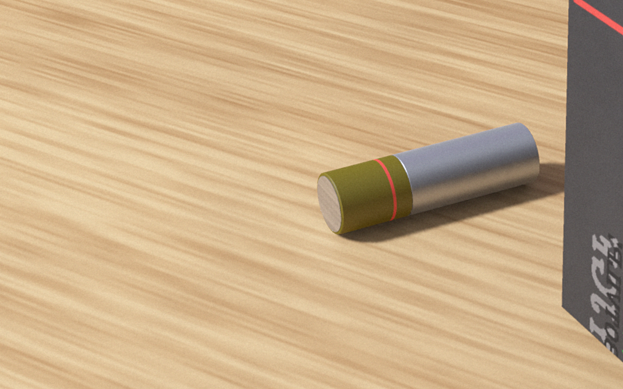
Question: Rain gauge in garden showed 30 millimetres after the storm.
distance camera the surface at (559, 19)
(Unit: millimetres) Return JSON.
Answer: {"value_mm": 528}

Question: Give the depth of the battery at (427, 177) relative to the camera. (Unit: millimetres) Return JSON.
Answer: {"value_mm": 435}

